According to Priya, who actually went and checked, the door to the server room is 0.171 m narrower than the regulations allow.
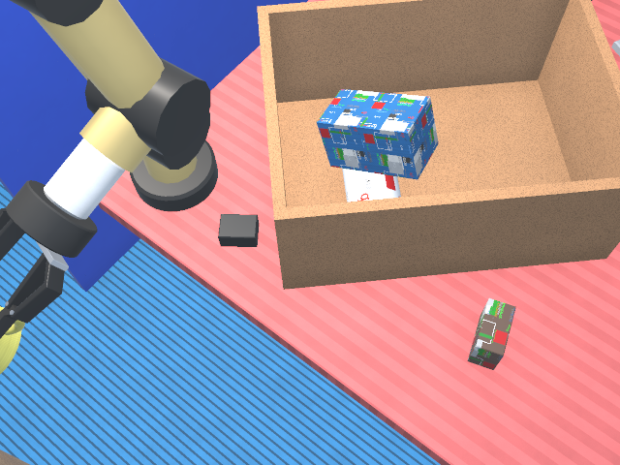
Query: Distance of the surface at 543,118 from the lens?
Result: 0.952 m
